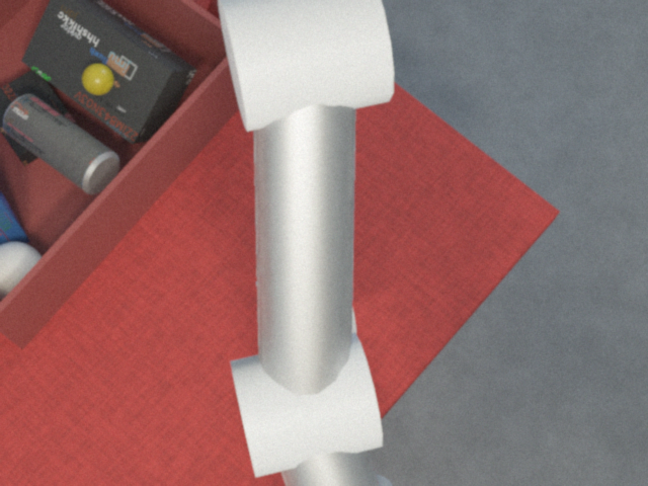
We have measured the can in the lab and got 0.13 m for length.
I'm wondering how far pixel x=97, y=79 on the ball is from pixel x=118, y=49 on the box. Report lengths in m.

I get 0.043 m.

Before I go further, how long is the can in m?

It's 0.13 m long.

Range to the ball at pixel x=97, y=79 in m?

1.079 m from the camera.

